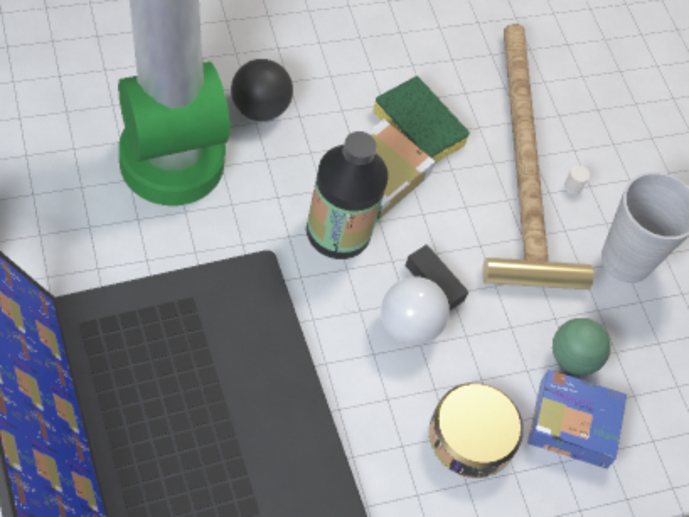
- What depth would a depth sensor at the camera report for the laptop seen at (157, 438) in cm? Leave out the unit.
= 113
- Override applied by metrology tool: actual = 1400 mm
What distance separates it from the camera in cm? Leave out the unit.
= 140
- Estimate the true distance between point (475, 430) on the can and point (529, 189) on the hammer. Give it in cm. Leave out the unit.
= 36
